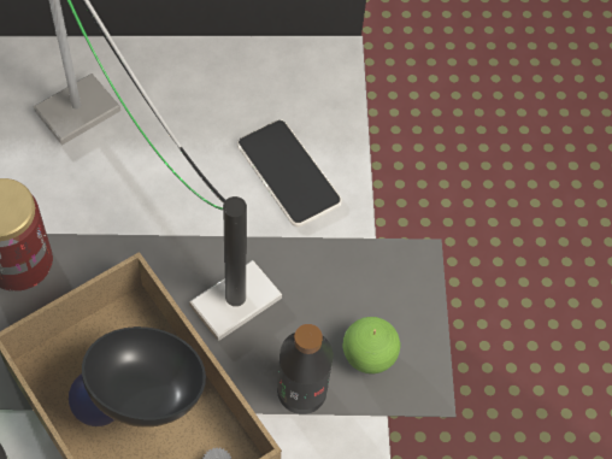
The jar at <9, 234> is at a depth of 1.3 m.
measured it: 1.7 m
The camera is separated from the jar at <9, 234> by 1.7 m.
